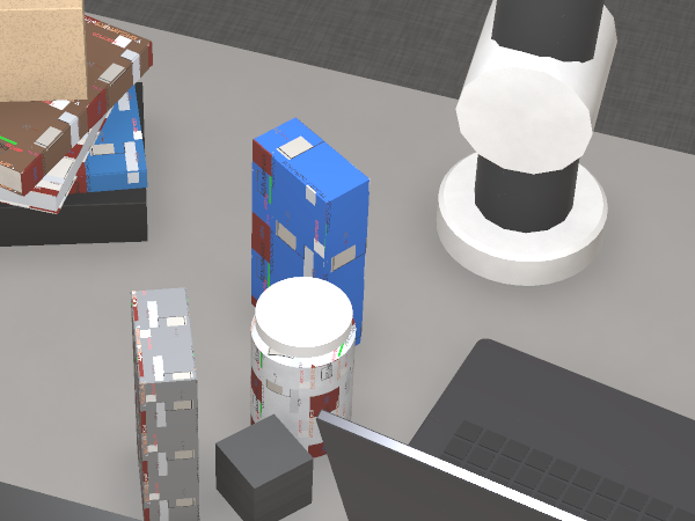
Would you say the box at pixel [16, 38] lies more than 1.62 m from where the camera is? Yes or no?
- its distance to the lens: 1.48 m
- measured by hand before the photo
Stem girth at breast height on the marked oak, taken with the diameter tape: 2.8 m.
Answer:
No.
